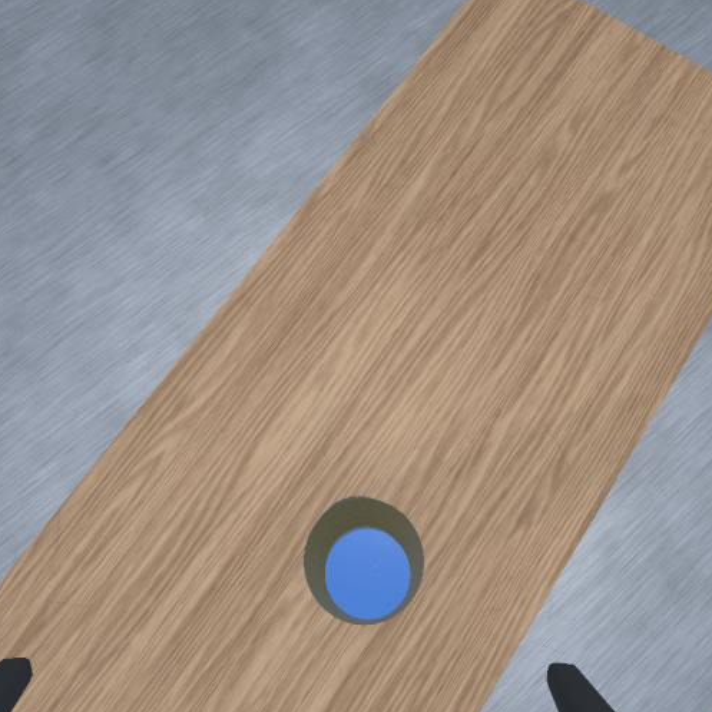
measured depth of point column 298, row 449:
12in
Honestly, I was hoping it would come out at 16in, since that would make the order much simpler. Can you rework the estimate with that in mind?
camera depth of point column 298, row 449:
12in
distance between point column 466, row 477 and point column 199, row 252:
8in
